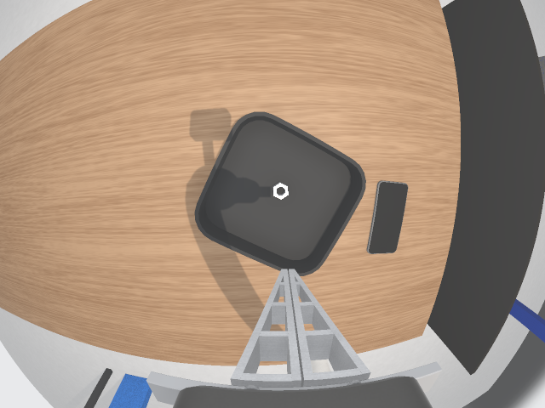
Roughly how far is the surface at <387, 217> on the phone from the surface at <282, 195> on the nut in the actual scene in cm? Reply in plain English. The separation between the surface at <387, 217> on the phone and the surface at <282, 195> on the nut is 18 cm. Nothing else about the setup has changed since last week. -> Straight line: 18 cm.
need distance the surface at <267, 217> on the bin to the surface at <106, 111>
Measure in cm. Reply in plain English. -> Straight line: 32 cm.
